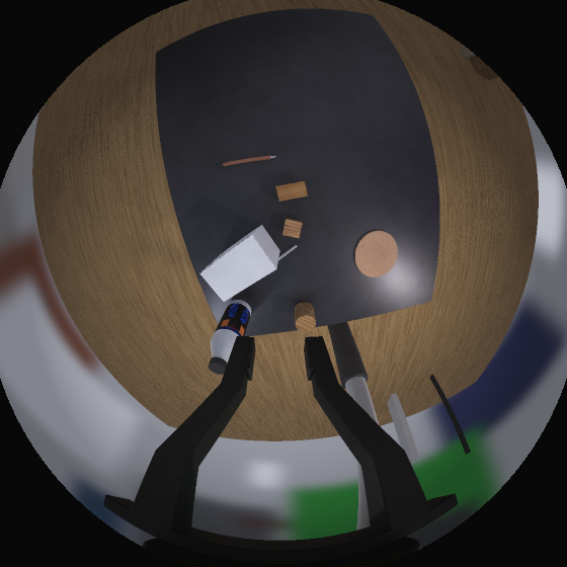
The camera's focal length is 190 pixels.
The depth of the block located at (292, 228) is 30.7 centimetres.
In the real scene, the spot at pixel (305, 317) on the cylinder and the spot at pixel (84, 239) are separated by 265.6 centimetres, point to point.
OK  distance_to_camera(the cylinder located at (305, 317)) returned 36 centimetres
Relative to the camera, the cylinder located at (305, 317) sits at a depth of 36 centimetres.
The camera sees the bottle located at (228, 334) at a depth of 30.4 centimetres.
